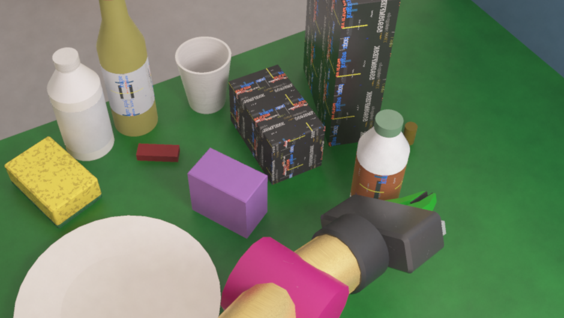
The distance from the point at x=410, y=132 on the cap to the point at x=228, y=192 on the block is 270 mm.
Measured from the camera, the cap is 901 mm away.
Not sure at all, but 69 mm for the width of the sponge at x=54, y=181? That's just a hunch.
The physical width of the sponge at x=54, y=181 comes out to 73 mm.
